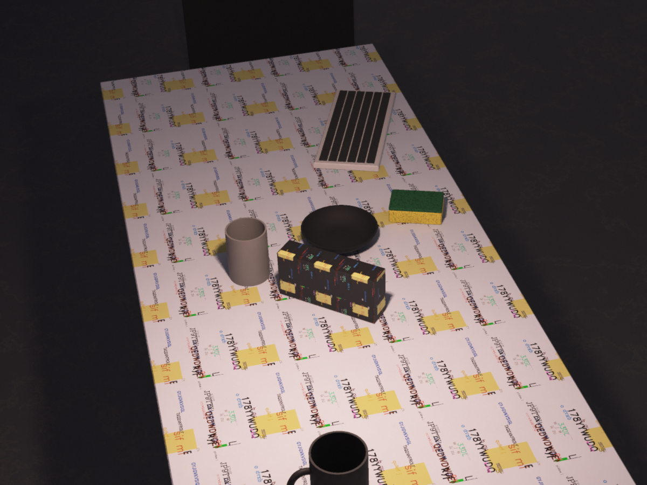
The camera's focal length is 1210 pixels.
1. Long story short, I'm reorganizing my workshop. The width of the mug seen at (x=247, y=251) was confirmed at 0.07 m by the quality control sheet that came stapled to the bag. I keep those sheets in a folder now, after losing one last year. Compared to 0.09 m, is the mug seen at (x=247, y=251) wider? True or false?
False
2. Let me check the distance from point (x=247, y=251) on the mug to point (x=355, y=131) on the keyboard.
0.52 m
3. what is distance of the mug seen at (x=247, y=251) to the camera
2.05 m
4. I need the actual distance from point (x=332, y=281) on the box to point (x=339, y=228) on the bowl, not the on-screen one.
0.24 m
